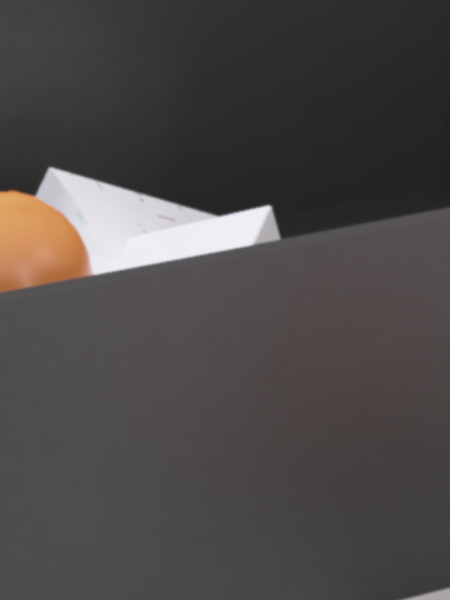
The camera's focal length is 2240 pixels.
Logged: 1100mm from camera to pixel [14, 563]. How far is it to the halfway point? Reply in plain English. Going by the figure you gave, it's 550mm.
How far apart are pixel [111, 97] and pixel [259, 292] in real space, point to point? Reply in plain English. The segment joining pixel [111, 97] and pixel [259, 292] has a length of 426mm.
